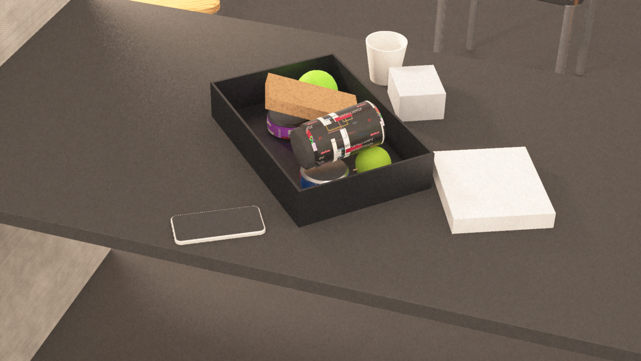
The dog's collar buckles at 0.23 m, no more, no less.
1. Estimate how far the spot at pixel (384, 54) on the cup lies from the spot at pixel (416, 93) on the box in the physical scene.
Roughly 0.12 m
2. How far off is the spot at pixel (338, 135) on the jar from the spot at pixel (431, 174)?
Roughly 0.19 m
